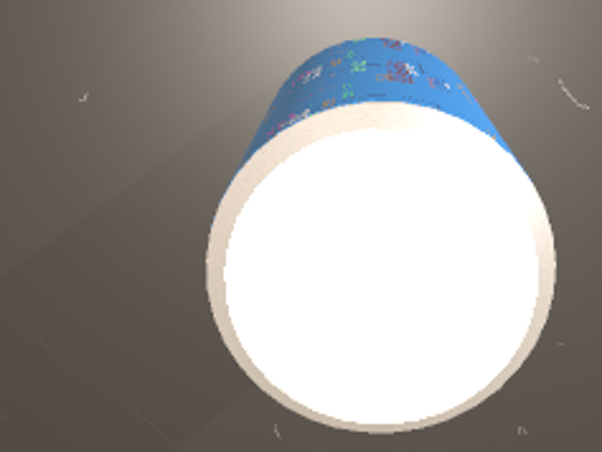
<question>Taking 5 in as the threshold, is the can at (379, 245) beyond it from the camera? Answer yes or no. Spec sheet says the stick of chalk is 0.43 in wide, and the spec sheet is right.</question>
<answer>yes</answer>
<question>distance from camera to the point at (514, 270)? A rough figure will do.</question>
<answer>7 in</answer>
